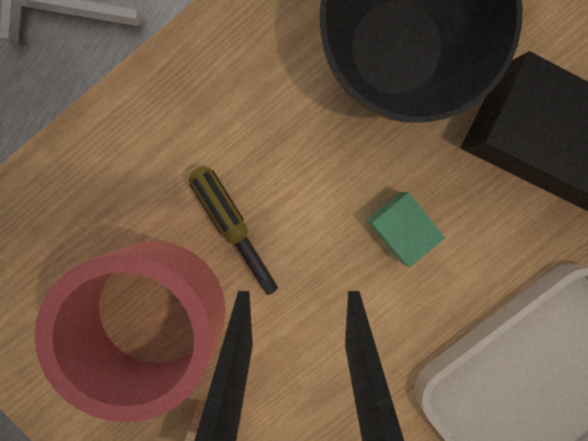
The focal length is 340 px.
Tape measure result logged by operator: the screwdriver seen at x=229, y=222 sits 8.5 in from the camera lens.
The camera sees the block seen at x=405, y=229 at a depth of 8.6 in.
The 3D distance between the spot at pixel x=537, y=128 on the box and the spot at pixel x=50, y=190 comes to 12.1 in.
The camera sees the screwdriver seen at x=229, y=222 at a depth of 8.5 in.
